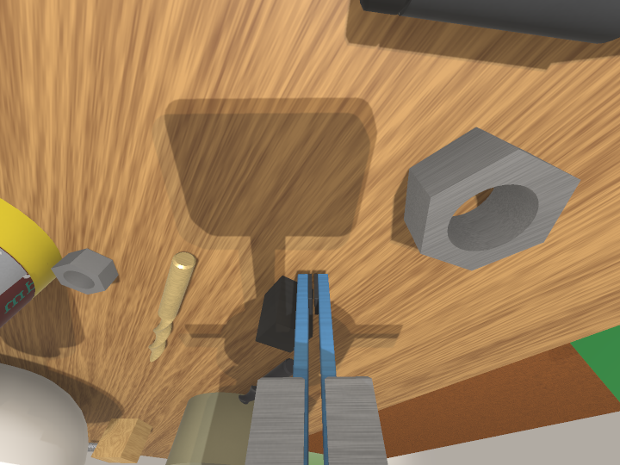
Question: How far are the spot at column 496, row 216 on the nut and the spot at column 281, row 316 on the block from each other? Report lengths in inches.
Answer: 3.6 inches.

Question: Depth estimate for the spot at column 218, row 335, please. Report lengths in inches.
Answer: 6.3 inches.

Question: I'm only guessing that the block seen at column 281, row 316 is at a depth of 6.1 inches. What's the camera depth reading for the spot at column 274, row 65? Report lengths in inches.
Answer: 2.6 inches.

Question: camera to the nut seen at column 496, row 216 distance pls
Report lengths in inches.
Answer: 3.4 inches.

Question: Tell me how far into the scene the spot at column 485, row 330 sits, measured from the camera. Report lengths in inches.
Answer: 5.8 inches.

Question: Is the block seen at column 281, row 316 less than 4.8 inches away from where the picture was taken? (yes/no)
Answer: Yes.

